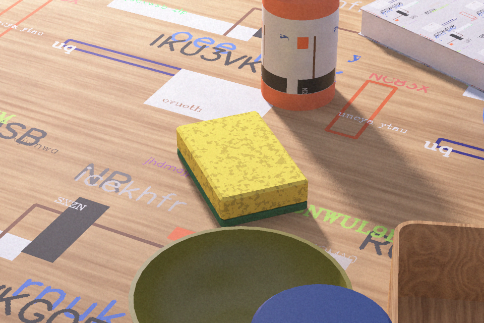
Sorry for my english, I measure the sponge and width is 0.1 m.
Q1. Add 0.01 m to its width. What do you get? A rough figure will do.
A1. 0.11 m

